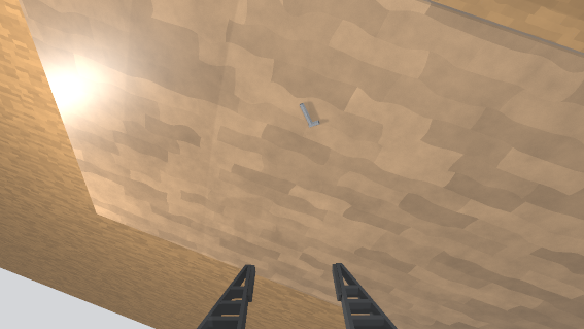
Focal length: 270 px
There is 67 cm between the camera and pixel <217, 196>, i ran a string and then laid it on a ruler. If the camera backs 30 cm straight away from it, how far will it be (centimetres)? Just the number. 97
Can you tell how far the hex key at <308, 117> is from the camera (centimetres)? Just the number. 46.8
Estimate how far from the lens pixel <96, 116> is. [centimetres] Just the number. 59
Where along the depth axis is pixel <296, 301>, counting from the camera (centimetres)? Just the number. 252.1
